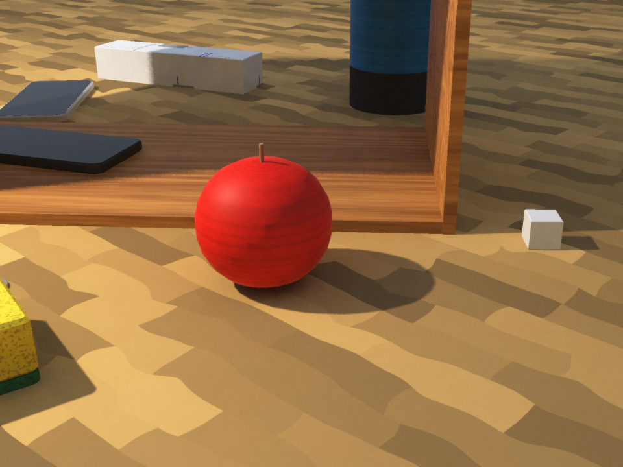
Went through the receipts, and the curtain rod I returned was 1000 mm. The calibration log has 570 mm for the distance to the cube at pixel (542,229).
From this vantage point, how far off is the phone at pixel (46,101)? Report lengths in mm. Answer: About 935 mm
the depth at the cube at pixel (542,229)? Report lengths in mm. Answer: 570 mm
